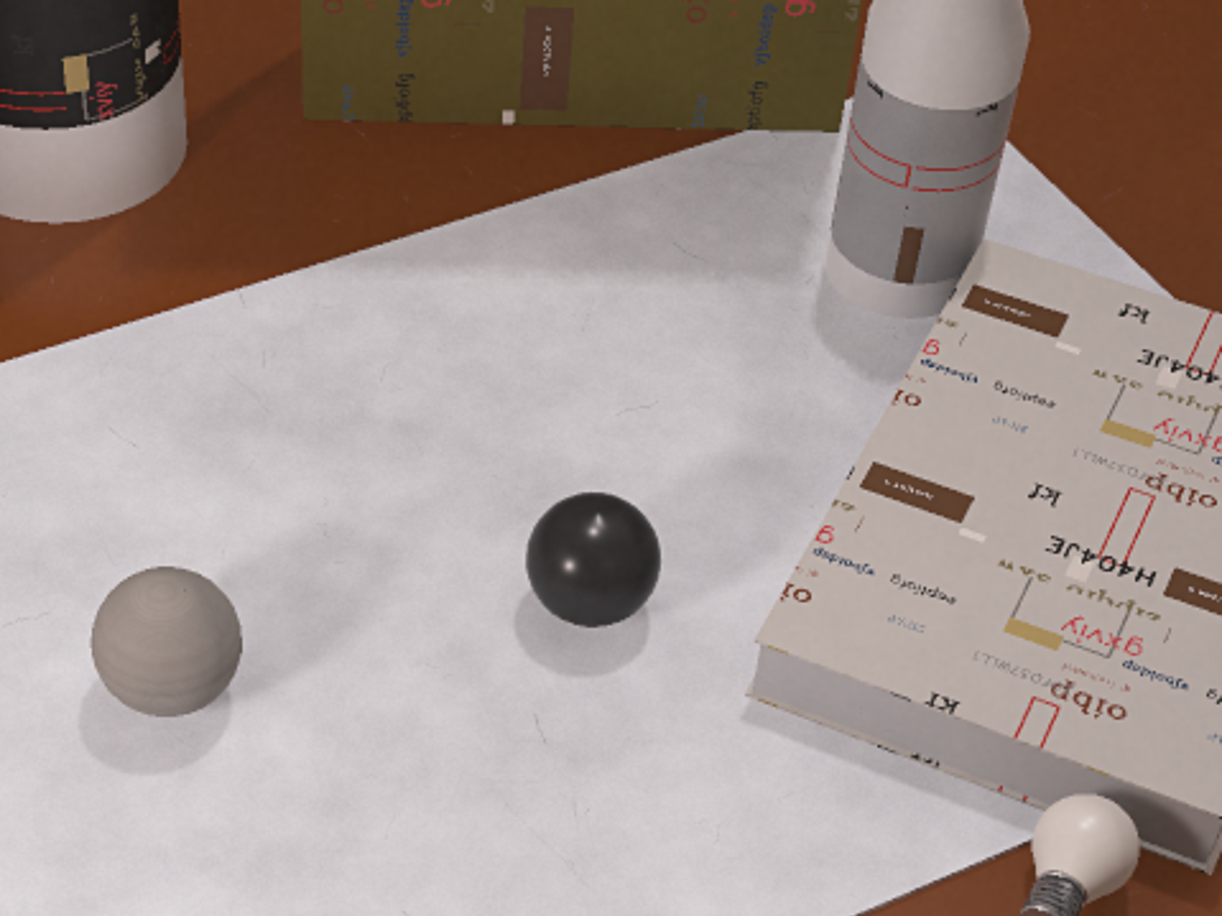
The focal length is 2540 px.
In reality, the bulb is 2.5 cm wide.
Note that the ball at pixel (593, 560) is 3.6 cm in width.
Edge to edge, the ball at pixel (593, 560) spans 3.6 cm.
